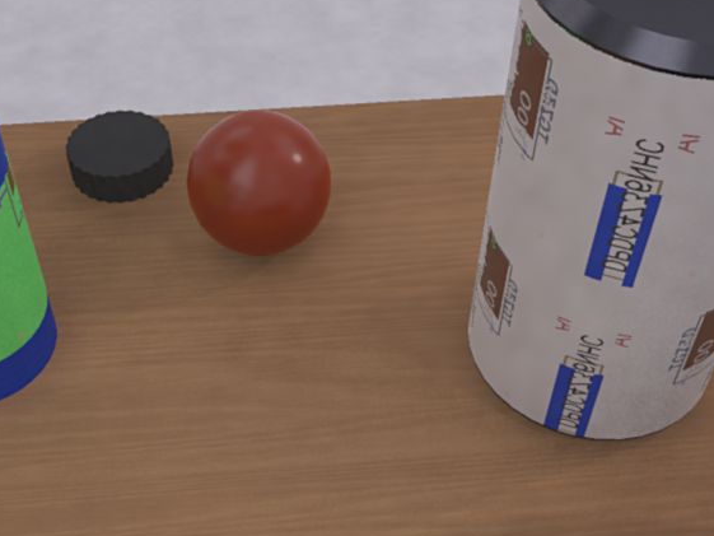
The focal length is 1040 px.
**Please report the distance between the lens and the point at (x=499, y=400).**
around 28.3 cm

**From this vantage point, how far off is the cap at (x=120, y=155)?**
around 33.1 cm

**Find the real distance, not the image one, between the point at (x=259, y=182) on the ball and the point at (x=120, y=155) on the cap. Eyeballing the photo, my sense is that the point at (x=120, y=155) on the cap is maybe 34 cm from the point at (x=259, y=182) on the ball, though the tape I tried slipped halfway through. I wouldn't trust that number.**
around 6.7 cm

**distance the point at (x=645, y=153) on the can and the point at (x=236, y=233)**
around 12.9 cm

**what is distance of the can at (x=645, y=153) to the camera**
around 20.2 cm

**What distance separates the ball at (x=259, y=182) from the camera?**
around 28.7 cm

